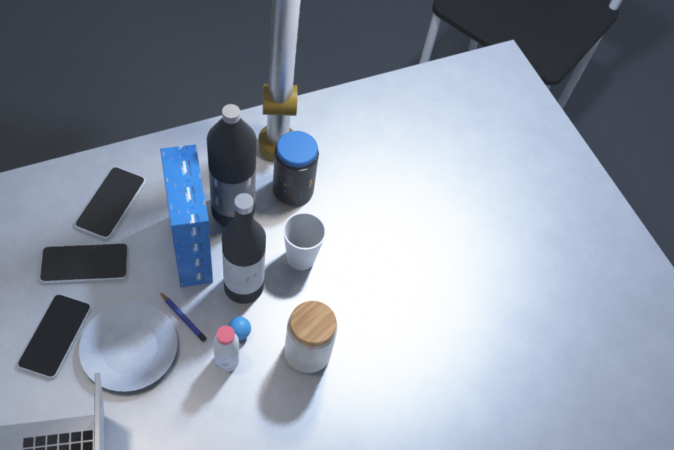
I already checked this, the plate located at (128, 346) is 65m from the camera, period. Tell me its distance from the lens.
I think there's been a mix-up: it looks like 1.39m, not 65m.
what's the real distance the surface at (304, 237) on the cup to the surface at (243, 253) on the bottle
0.23m
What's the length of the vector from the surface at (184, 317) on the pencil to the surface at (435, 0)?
1.3m
